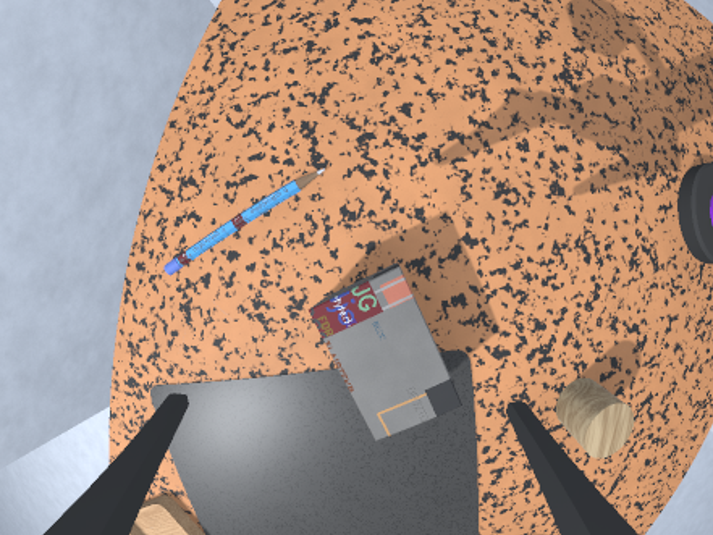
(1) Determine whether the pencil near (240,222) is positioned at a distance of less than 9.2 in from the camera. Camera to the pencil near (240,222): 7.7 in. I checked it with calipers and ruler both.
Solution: Yep
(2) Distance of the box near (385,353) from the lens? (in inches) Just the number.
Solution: 6
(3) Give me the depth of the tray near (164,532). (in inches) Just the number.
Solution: 8.8
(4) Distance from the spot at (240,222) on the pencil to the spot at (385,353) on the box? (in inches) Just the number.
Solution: 4.3
